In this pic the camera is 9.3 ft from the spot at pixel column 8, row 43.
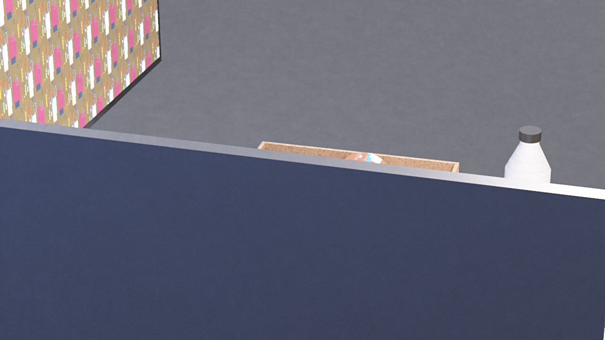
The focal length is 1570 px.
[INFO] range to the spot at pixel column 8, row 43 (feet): 9.3
